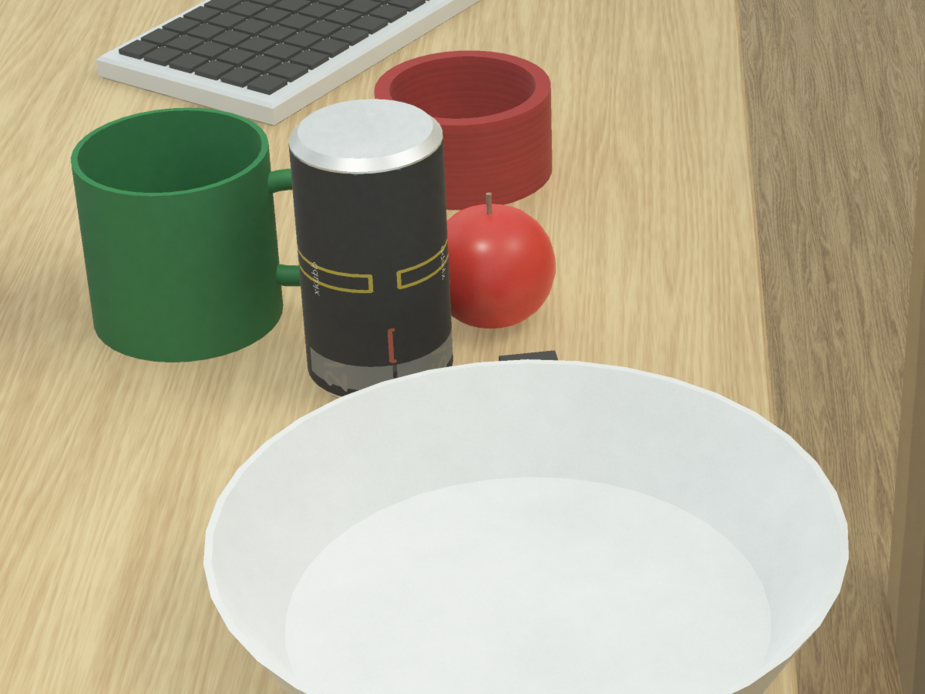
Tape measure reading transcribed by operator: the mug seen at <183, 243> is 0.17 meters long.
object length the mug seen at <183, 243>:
0.17 meters
